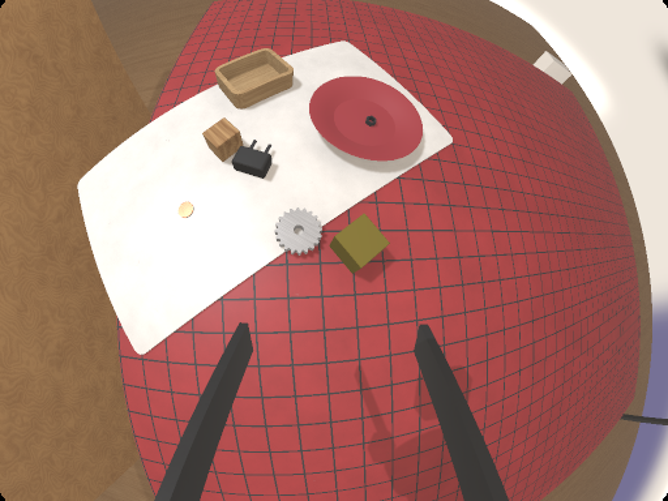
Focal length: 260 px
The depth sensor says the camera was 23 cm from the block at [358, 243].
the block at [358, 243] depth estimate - 23 cm
